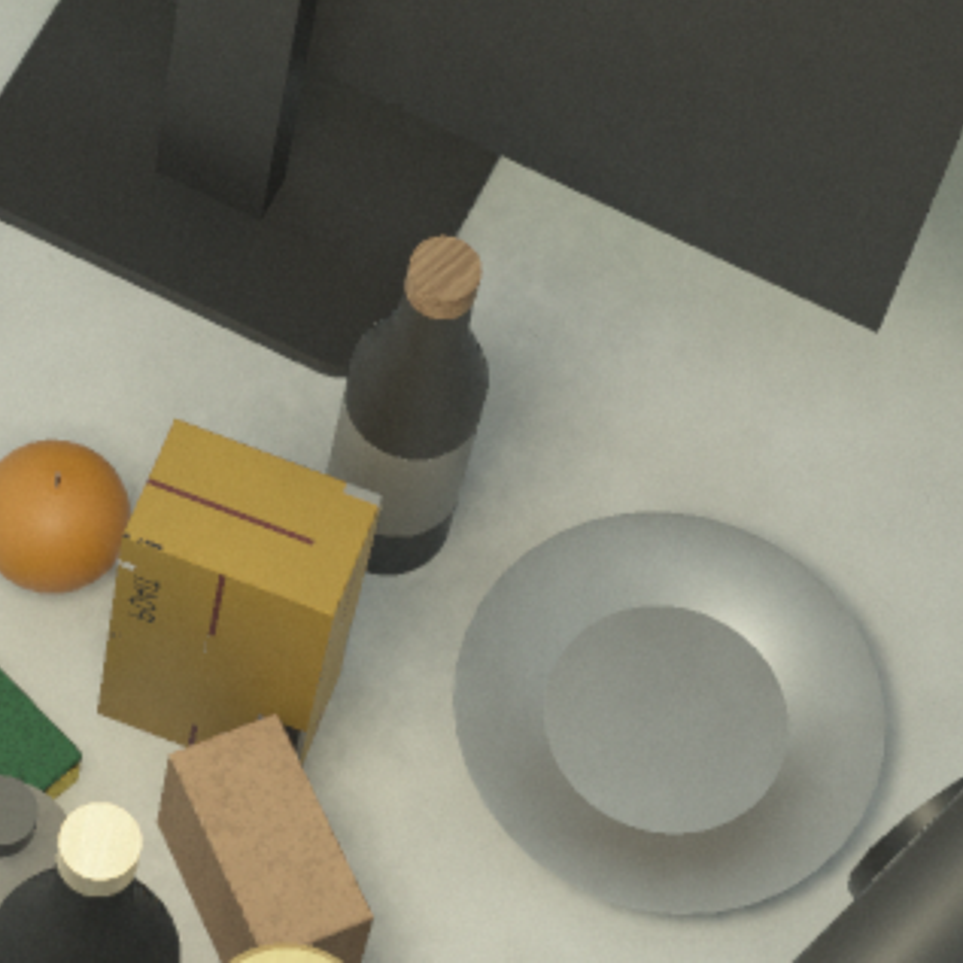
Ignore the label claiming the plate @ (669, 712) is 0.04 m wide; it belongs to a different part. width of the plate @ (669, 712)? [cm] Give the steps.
Distance from the camera ≈ 213.1 cm
Edge pixels: (517, 560), (822, 865)
Size in pixels = √((822 − 517)² + (865 − 560)²) = 431 px
Focal length ≈ 4810 px
Actual size = distance from the camera × size in pixels / focal length = 213.1 × 431 / 4810 = 19.1 cm
